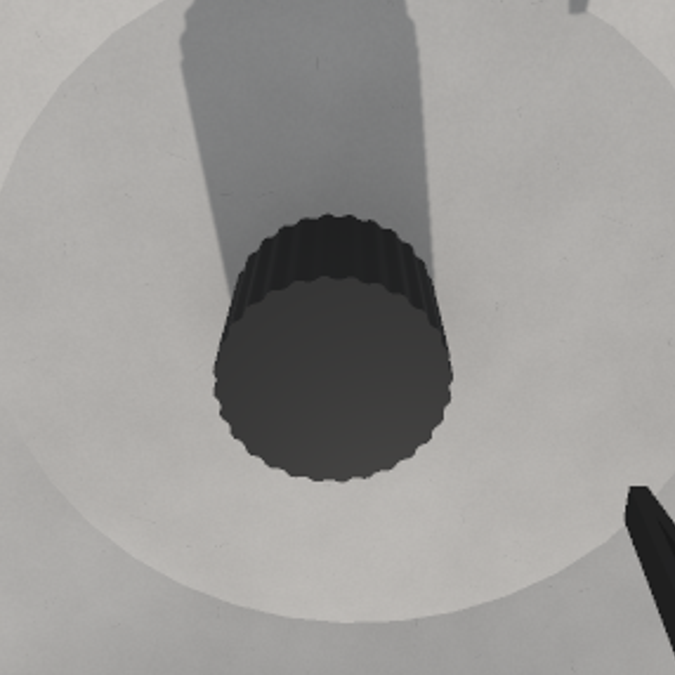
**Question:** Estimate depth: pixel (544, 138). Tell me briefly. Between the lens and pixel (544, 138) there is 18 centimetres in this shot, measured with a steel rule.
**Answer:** The depth is 18 centimetres.

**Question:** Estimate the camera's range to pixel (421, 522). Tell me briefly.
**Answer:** The camera is 23.3 centimetres from pixel (421, 522).

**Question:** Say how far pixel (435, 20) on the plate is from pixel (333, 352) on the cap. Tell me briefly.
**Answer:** It comes to 7.3 centimetres.

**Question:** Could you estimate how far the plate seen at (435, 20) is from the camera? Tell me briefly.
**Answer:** The depth is 16.8 centimetres.

